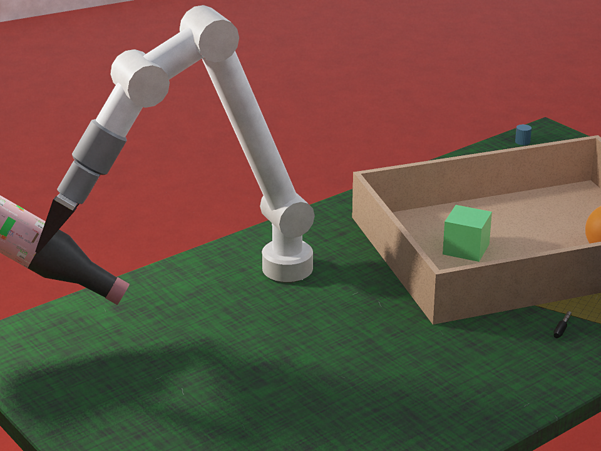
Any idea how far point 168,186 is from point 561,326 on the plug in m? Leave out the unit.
1.87

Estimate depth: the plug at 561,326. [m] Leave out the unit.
1.61

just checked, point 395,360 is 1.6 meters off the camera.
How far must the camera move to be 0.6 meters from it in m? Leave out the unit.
1

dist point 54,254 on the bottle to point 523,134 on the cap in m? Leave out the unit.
0.91

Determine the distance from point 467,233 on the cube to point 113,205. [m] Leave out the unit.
1.69

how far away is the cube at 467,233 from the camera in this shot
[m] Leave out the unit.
1.79

